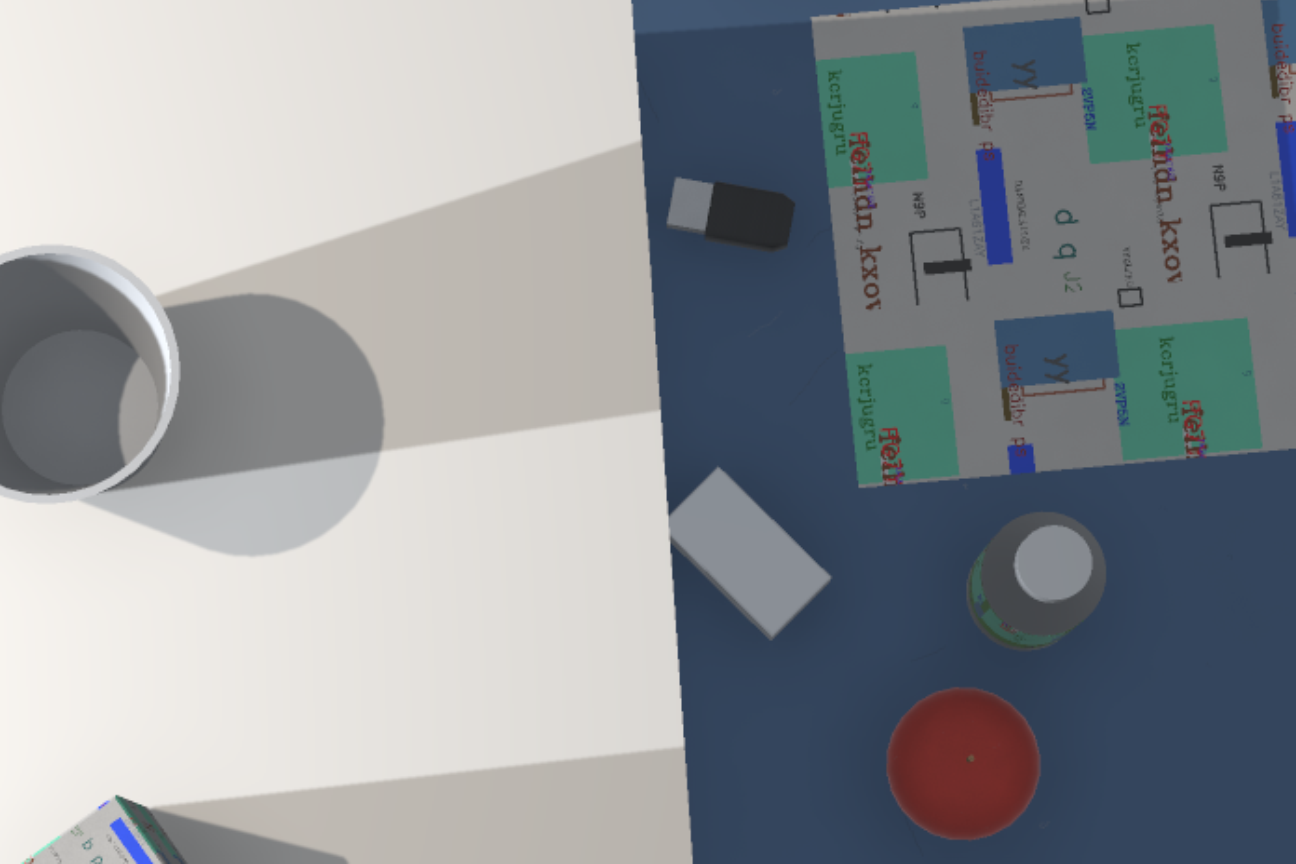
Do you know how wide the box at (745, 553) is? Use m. about 0.04 meters
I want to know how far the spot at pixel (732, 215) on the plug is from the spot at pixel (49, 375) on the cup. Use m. about 0.43 meters
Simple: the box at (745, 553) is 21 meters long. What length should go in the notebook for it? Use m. It looks closer to 0.07 meters, so I'd double-check that 21 meters.
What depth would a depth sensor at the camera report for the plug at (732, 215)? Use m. about 1.73 meters
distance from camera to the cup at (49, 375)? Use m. about 1.4 meters
